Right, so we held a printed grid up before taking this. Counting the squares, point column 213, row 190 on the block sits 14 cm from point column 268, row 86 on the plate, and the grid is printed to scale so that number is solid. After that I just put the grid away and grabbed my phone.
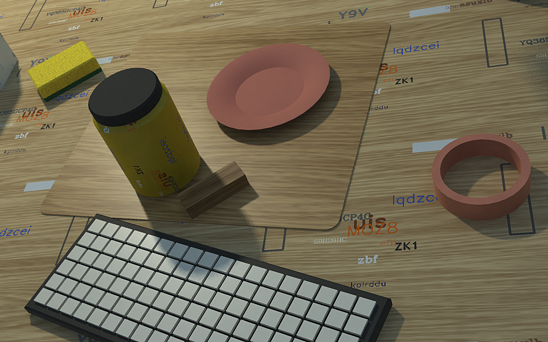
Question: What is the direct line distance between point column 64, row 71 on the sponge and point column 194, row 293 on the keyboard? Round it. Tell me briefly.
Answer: 35 cm

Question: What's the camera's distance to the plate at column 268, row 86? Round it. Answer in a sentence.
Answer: That's 69 cm.

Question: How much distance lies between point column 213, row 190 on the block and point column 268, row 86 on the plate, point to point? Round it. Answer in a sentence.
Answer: It comes to 14 cm.

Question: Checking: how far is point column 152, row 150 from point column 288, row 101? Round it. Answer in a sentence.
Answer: It comes to 15 cm.

